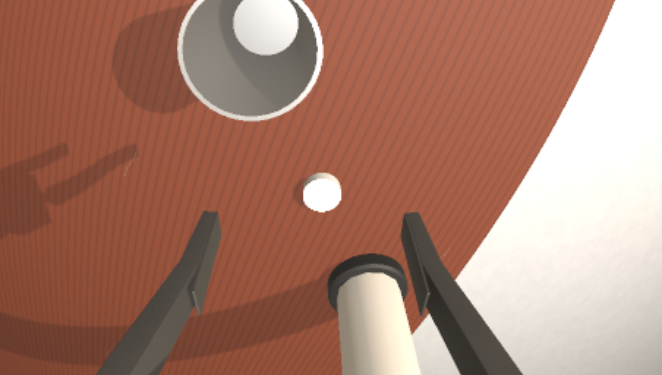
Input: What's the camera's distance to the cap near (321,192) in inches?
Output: Approx. 15 inches.
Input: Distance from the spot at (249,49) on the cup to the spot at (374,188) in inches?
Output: Approx. 7 inches.
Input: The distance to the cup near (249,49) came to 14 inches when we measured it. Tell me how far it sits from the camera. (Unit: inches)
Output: 14 inches.
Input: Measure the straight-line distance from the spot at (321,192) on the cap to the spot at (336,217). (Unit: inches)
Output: Approx. 2 inches.
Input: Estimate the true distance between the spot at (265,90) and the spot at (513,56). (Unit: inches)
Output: Approx. 10 inches.
